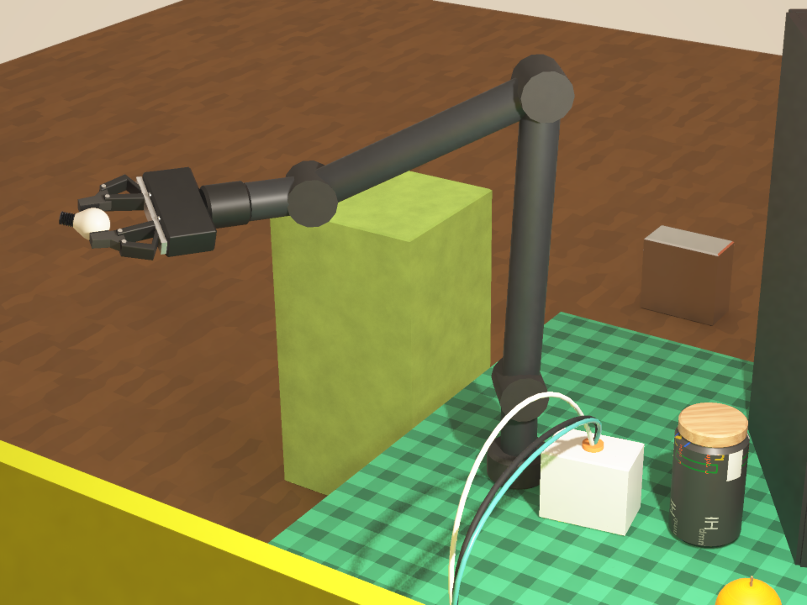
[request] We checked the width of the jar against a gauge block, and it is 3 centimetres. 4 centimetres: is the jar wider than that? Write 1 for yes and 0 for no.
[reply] 0
